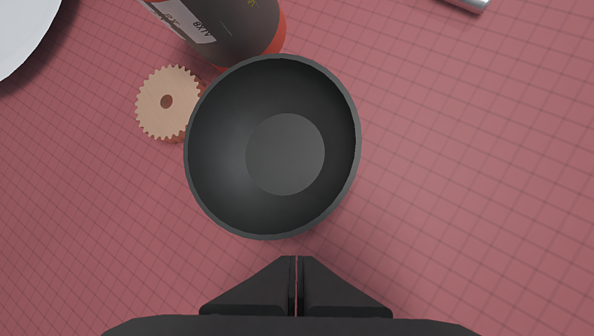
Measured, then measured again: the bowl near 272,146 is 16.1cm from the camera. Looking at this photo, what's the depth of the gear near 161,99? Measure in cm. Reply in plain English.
The camera is 17.7cm from the gear near 161,99.
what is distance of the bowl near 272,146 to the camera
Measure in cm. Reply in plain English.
The depth is 16.1cm.
